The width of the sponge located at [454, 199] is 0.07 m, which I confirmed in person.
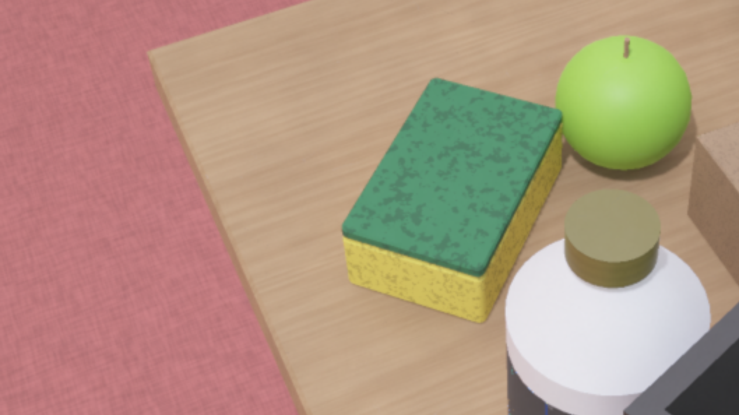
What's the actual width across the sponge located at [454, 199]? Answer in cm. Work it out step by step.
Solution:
Physical size = 7.0 cm (as stated)
No estimate is needed, so the answer is 7.0 cm.
